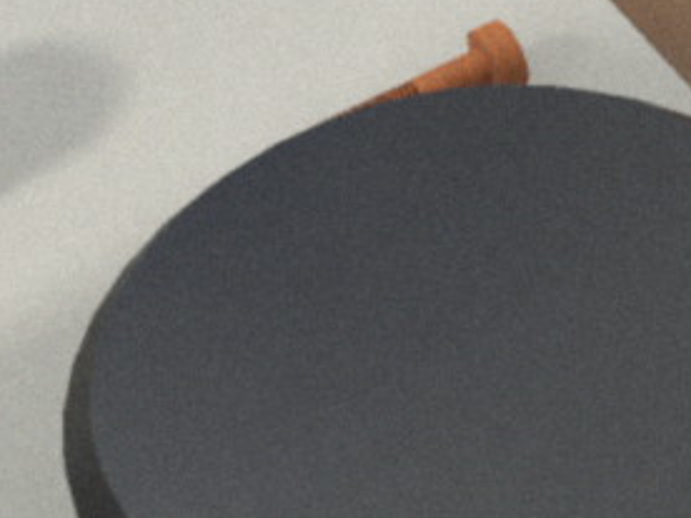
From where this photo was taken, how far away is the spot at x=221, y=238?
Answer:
33.1 centimeters
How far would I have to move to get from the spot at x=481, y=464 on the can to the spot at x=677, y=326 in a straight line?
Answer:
2.6 centimeters
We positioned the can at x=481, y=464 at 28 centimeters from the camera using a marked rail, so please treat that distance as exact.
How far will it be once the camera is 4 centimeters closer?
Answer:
24 centimeters
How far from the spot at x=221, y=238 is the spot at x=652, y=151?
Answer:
4.4 centimeters
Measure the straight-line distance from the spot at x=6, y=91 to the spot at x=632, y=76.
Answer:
7.9 centimeters
